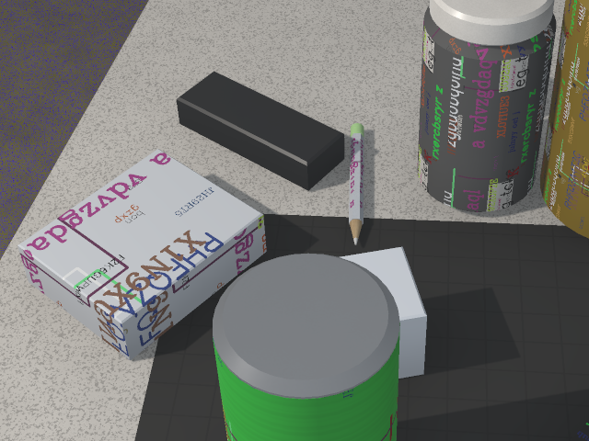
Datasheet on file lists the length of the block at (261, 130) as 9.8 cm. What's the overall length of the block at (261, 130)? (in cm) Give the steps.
Real size = 9.8 cm (given)
So the length is 9.8 cm.
